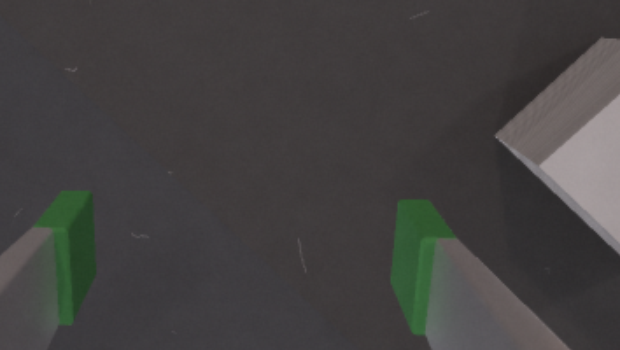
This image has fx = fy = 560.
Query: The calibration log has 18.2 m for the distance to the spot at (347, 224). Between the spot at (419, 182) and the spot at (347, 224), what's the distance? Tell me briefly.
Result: I'd say 2.6 cm.
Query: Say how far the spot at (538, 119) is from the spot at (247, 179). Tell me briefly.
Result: They're about 8.5 cm apart.
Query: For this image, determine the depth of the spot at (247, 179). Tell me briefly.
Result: About 17.9 cm from the camera.
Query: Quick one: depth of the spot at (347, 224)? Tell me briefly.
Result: About 18.2 cm, going by the photo. Is 18.2 m a typo?
